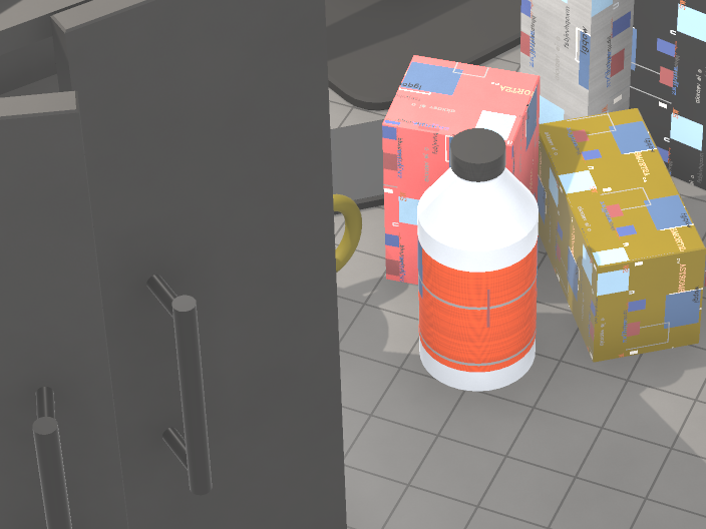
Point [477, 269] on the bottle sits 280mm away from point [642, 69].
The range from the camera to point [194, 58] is 1513mm.
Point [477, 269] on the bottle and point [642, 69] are 280mm apart.
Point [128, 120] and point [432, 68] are 528mm apart.
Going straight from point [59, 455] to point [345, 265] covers 597mm.
